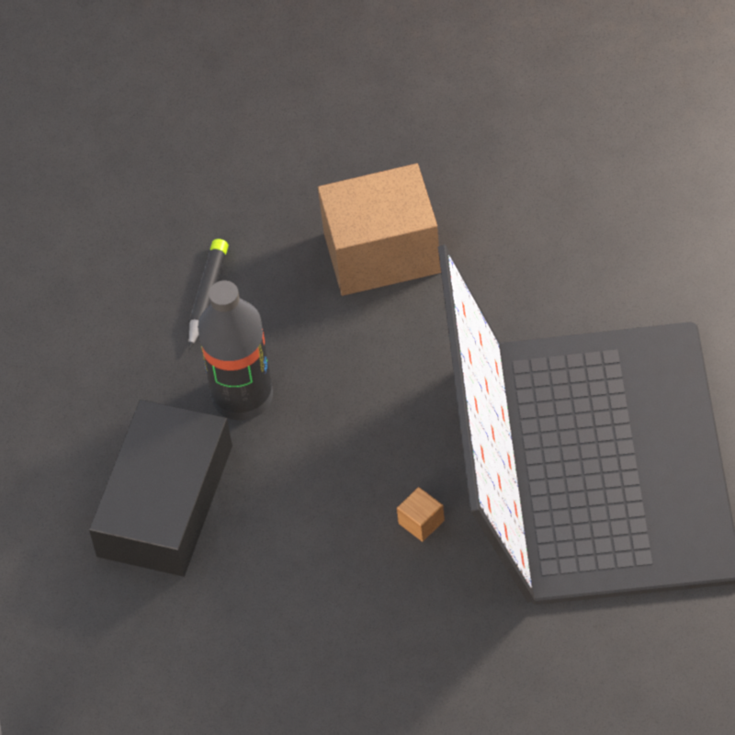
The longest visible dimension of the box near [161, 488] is 0.6 feet.
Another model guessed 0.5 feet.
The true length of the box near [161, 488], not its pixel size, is 0.6 feet.
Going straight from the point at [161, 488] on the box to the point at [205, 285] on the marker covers 0.9 feet.
